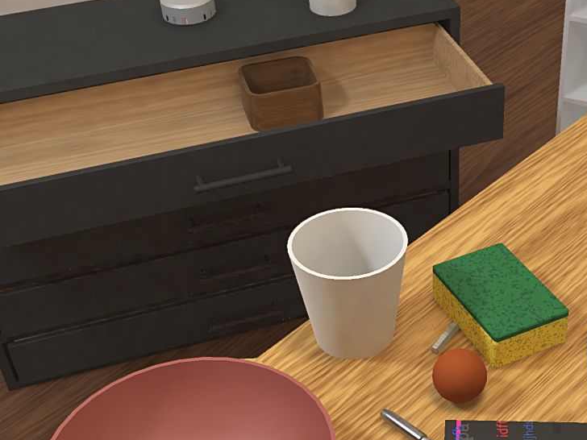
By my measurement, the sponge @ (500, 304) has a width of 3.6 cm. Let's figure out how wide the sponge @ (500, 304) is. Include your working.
Actual span = 3.6 cm, as given
Answer: 3.6 cm
